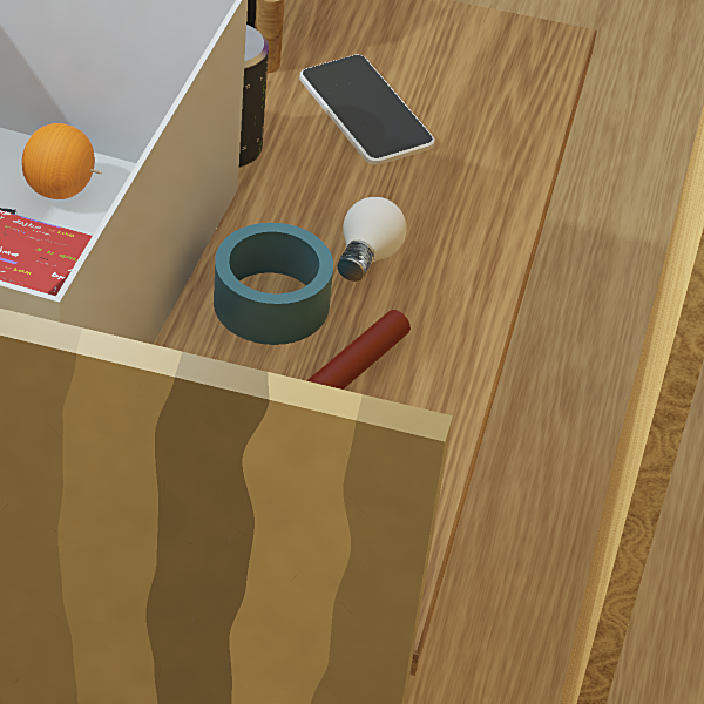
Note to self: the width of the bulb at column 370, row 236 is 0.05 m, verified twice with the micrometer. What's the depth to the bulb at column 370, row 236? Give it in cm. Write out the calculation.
Real span = 5.0 cm, as given
Edges: (345, 217), (386, 257)
Span in the image = sqrt((386 - 345)^2 + (257 - 217)^2) = 57 px
Focal length ≈ 2110 px
Depth = focal length * real span / span in the image = 2110 * 5.0 / 57 = 185.1 cm
